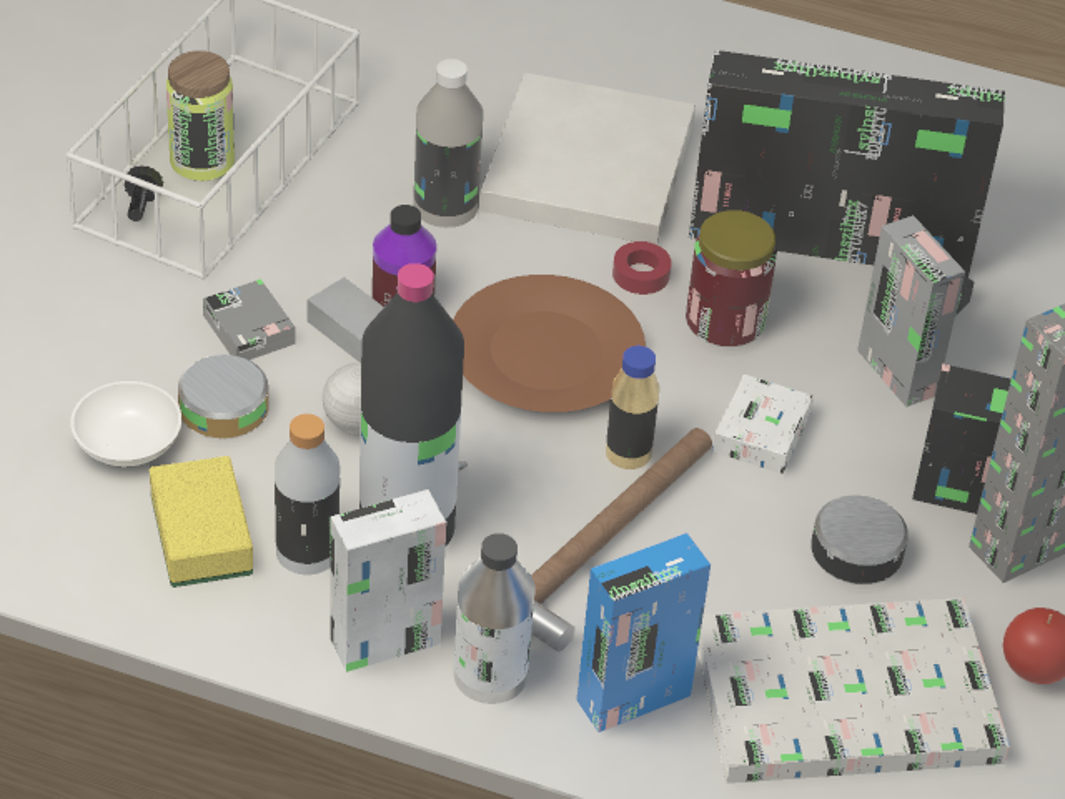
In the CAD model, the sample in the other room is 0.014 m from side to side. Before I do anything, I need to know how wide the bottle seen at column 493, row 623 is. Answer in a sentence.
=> I'd put it at 0.06 m.
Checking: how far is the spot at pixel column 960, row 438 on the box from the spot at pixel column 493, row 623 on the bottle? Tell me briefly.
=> About 0.49 m.
